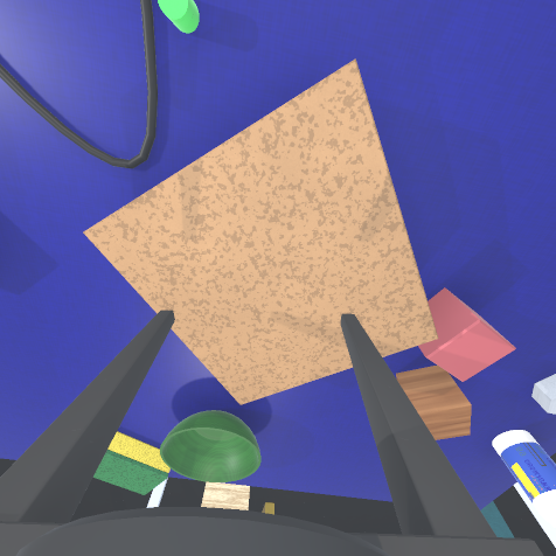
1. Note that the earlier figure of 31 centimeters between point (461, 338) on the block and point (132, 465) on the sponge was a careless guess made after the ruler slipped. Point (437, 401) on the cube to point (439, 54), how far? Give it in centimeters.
26.9 cm
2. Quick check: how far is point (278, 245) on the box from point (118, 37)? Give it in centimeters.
15.4 cm
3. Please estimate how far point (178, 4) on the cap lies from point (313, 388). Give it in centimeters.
32.3 cm
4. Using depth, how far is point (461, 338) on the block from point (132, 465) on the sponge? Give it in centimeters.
39.8 cm
